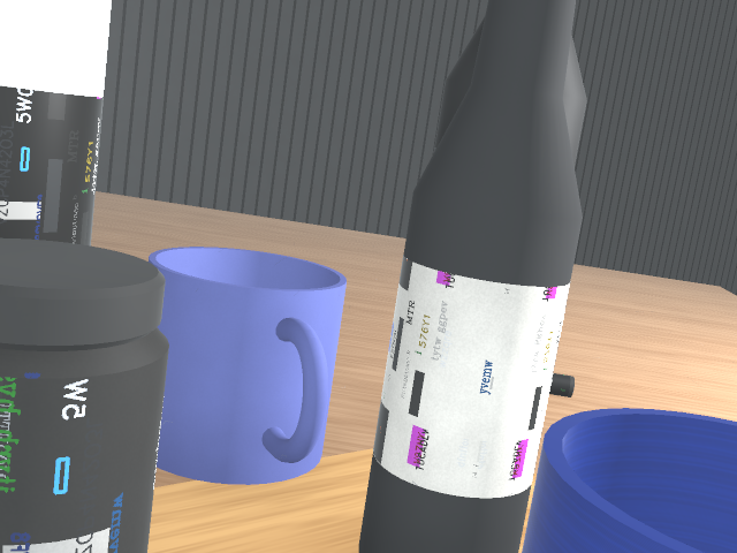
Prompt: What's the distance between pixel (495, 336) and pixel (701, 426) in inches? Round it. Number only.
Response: 5

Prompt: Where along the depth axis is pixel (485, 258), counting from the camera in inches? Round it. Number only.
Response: 11

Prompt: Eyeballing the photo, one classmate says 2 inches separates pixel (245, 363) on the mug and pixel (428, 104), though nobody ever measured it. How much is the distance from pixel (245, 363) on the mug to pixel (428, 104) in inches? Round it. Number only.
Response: 119

